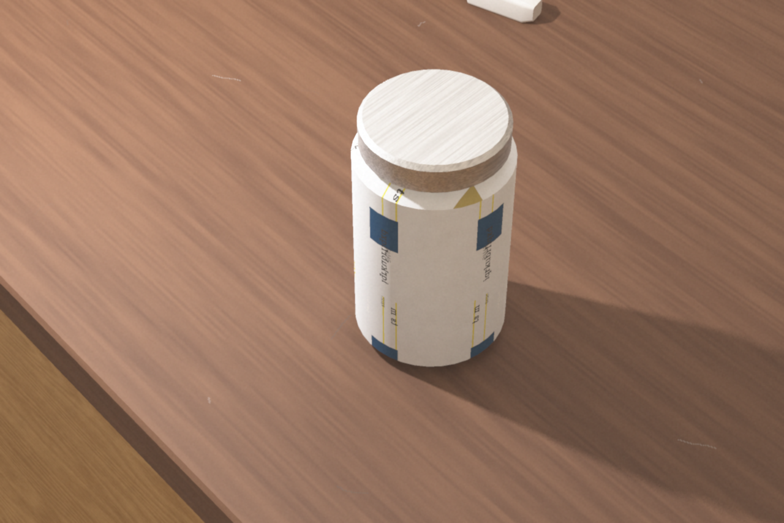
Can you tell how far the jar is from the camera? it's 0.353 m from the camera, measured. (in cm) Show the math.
Depth ~ 35.3 cm (from the question)
Answer: 35.3 cm
